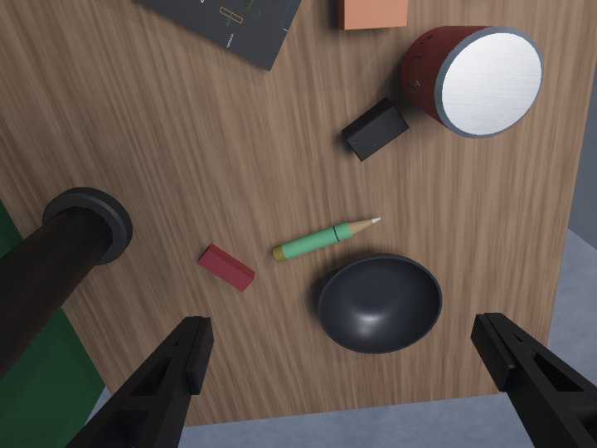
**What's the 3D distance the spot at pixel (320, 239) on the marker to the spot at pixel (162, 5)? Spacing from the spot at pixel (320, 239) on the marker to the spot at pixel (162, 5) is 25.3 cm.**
25.3 cm

